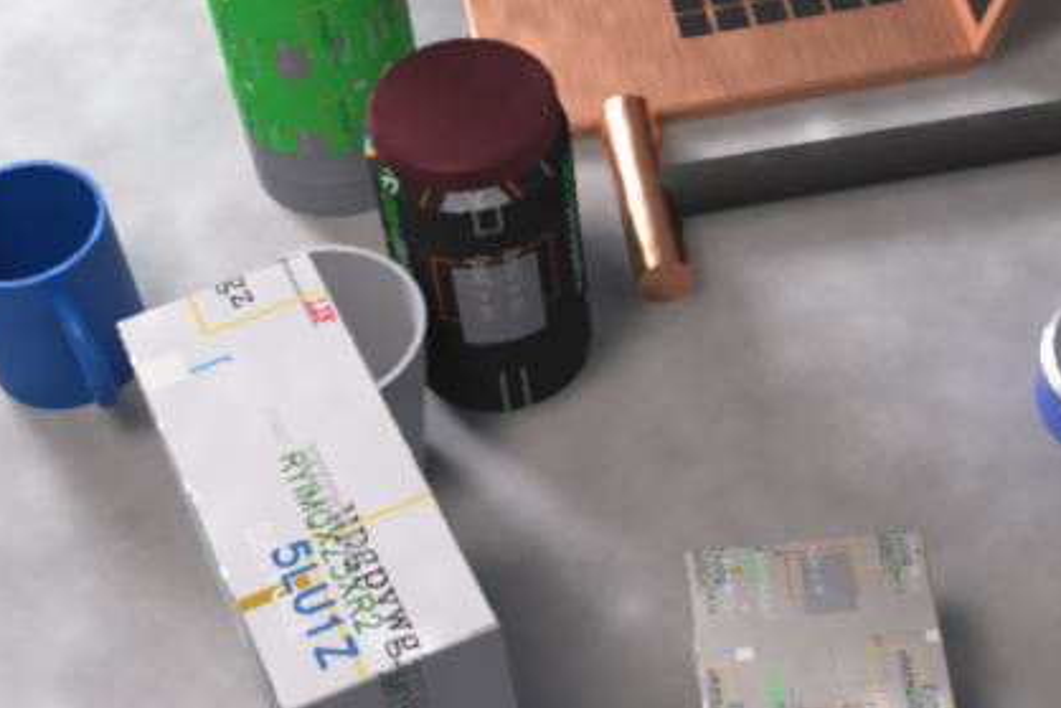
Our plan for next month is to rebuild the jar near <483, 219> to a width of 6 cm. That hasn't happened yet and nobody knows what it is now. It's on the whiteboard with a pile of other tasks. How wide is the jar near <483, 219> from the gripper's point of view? 8 cm
